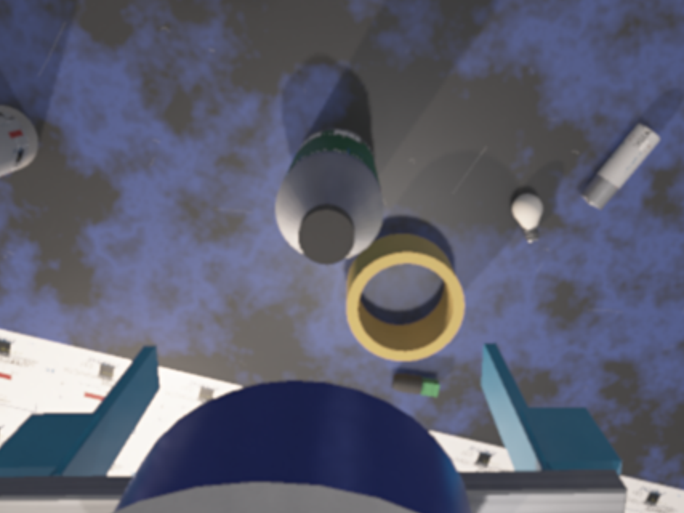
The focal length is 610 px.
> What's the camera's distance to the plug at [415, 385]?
0.538 m
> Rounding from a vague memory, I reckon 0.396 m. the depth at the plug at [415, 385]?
0.538 m
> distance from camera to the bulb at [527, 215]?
0.479 m
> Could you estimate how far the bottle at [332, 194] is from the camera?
0.337 m
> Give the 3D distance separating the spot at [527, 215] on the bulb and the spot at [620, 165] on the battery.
0.081 m
